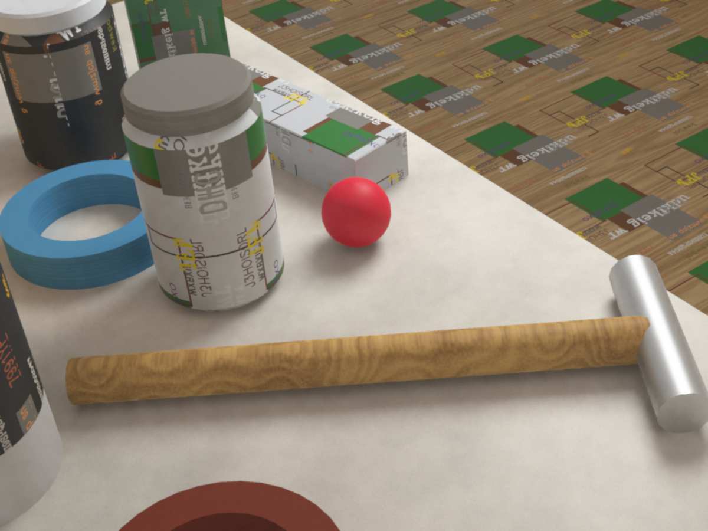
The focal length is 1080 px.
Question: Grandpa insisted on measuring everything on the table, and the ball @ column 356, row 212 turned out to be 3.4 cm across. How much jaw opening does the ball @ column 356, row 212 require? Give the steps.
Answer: Physical span ≈ 3.4 cm, as given
So the width is 3.4 cm.
